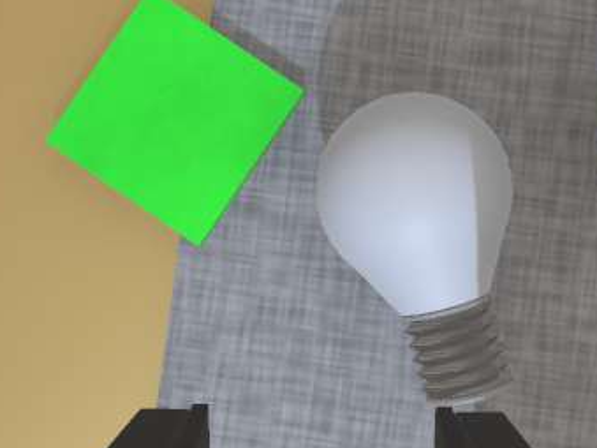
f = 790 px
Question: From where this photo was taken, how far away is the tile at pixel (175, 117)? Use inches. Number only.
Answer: 9.7

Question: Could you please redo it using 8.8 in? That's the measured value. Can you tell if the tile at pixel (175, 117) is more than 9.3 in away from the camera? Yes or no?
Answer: No

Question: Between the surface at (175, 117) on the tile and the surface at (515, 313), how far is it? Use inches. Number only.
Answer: 4.4

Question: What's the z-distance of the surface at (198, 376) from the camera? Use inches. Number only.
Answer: 9.1

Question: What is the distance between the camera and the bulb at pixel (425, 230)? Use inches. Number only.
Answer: 7

